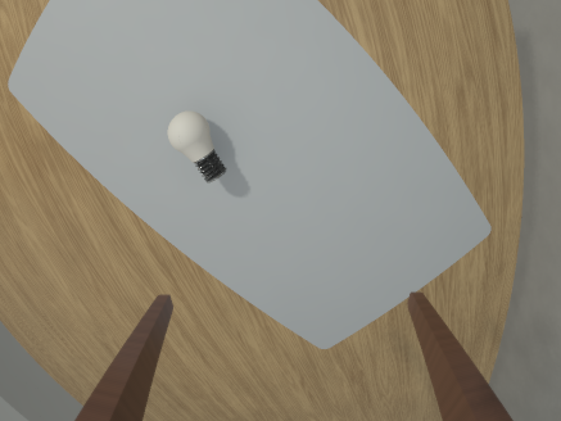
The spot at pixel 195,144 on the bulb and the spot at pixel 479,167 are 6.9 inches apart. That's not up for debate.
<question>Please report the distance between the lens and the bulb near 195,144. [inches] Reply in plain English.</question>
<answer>It's 6.3 inches away.</answer>
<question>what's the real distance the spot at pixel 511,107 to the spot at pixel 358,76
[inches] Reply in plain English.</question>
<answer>Straight line: 4.2 inches.</answer>
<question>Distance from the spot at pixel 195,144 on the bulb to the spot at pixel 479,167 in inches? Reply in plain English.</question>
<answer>It's 6.9 inches.</answer>
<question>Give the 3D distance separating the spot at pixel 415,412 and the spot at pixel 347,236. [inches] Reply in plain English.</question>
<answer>11.7 inches</answer>
